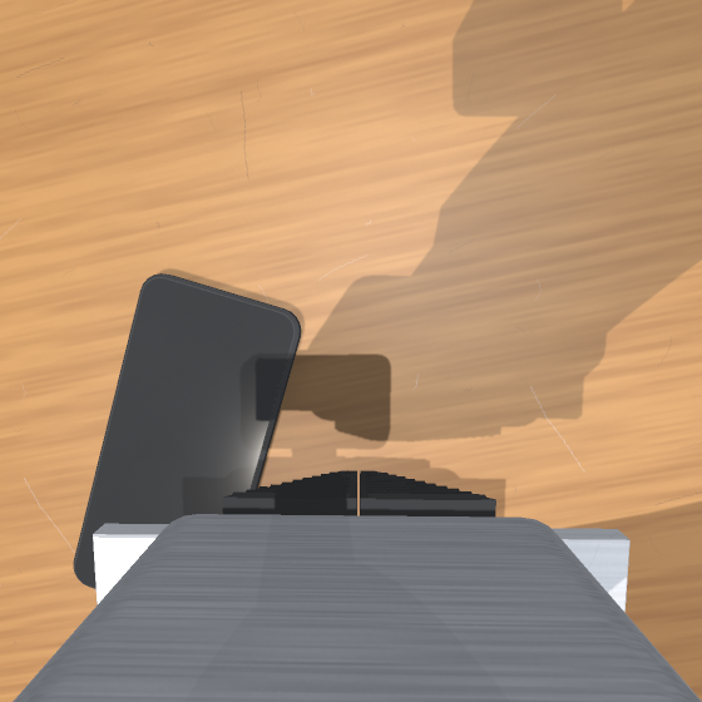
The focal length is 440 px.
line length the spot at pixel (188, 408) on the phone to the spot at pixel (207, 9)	164 mm.
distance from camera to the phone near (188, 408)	187 mm.
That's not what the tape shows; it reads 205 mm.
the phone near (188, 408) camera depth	205 mm.
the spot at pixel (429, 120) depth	197 mm.
